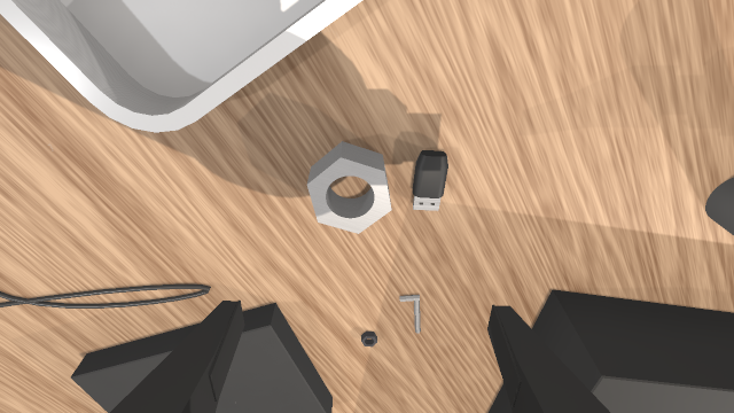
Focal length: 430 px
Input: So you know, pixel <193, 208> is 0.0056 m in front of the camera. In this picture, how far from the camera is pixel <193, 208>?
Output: About 0.237 m, going by the photo. Is 0.0056 m a typo?
